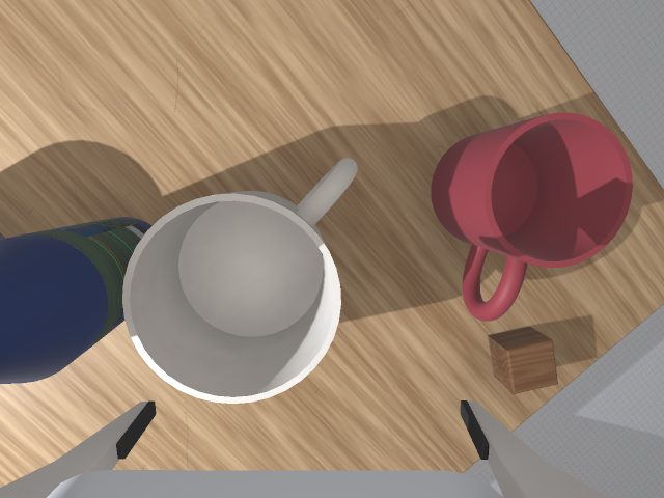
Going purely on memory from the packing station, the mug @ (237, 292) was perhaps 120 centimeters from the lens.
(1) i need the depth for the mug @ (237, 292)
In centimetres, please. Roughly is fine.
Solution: Its depth is about 27 centimeters.
